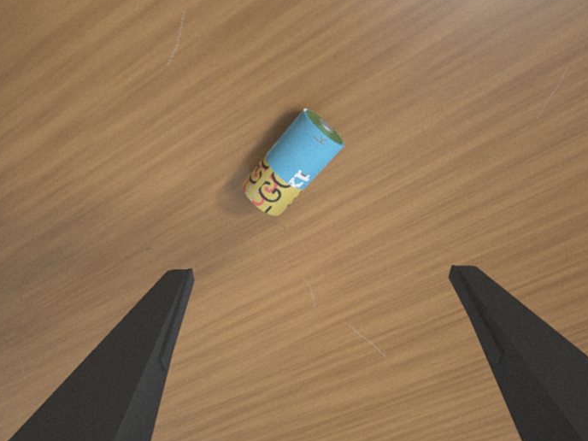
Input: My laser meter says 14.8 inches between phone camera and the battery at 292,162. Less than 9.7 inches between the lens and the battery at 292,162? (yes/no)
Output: No
